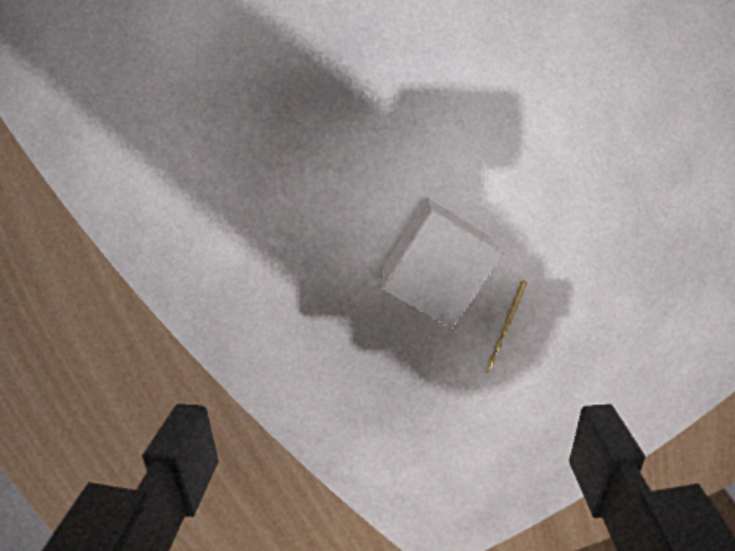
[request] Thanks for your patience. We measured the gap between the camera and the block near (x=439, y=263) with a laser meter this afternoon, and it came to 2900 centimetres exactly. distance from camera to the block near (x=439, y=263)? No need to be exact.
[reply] Roughly 19 centimetres. The 2900 centimetres figure must have the wrong number or unit.
